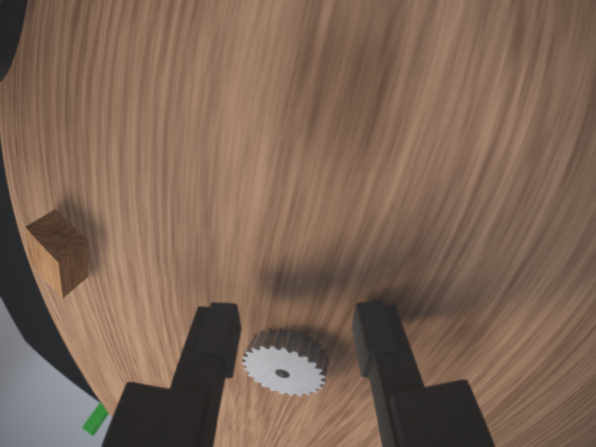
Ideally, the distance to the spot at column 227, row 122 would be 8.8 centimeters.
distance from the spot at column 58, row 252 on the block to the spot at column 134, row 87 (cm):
8.9
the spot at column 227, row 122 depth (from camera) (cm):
8.3
